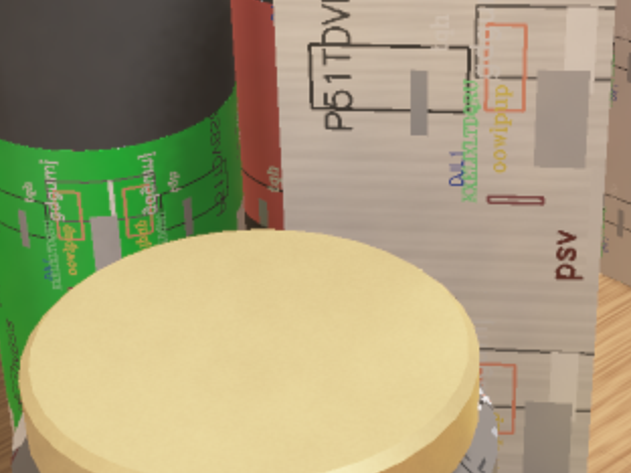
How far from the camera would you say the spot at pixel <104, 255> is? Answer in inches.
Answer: About 16.8 in
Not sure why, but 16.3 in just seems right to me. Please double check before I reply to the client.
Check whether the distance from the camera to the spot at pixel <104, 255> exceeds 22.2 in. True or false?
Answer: False
